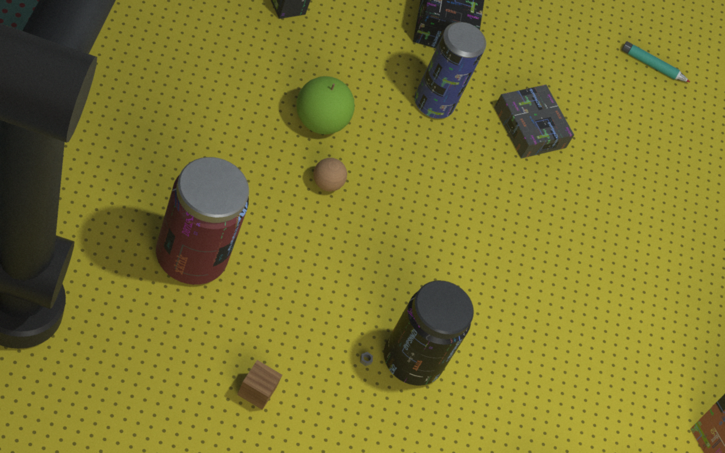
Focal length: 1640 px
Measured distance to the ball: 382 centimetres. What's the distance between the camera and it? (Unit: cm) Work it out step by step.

Depth = 382.0 cm (given)
So the depth is 382.0 cm.
